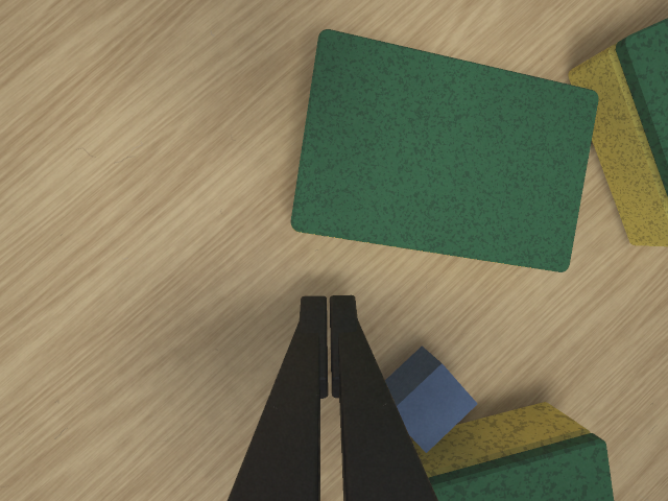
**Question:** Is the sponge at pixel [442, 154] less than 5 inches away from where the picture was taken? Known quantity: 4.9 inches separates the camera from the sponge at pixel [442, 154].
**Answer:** Yes

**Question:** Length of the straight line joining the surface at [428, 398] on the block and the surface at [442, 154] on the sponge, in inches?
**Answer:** 3.6

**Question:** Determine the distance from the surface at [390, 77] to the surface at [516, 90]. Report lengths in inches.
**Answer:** 1.9

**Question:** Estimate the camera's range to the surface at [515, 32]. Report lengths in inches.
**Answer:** 5.9

